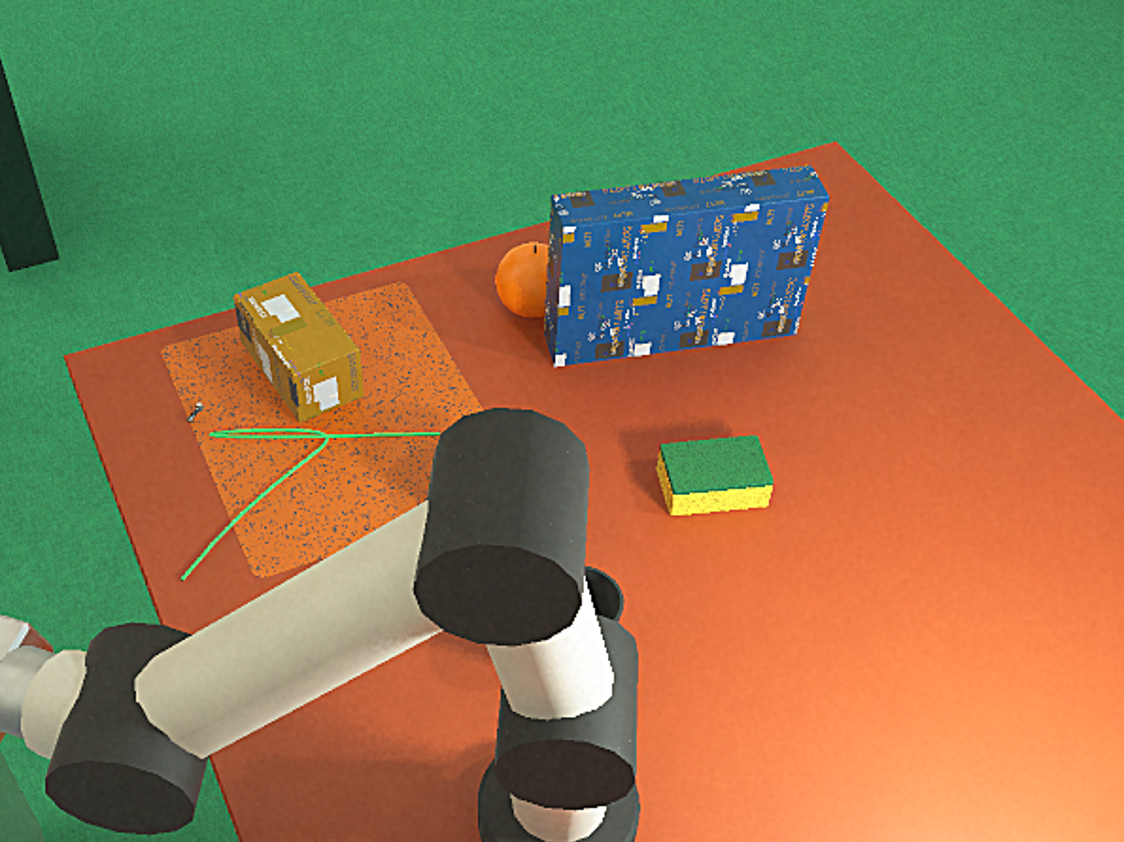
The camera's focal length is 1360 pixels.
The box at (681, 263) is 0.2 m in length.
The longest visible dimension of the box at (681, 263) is 0.2 m.
